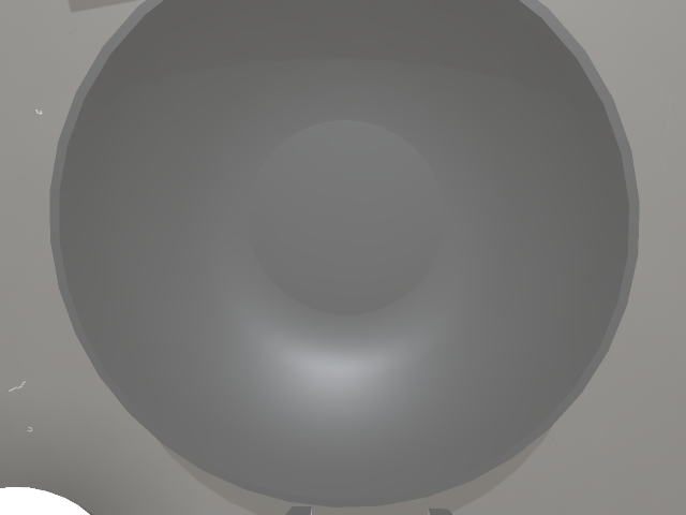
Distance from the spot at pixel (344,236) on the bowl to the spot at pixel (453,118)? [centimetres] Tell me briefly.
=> Around 5.9 cm, point to point.
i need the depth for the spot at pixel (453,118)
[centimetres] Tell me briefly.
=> Estimated at 22.9 cm.
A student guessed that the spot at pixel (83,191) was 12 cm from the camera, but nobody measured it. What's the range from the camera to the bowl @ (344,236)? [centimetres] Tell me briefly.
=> Roughly 24.6 cm from the viewpoint.
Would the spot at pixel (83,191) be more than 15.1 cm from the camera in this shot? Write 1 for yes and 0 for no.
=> 1
